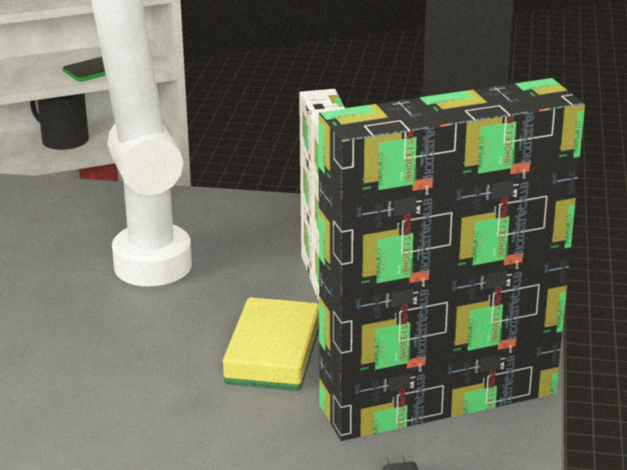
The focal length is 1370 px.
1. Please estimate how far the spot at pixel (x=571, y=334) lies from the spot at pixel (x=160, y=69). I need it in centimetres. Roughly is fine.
About 89 centimetres
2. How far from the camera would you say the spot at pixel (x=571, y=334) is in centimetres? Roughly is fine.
About 251 centimetres
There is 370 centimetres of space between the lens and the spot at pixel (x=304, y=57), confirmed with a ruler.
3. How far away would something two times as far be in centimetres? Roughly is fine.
740 centimetres
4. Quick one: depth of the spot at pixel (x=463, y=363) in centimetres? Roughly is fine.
About 112 centimetres
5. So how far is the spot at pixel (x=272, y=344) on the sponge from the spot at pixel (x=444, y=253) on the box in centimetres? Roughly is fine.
About 21 centimetres
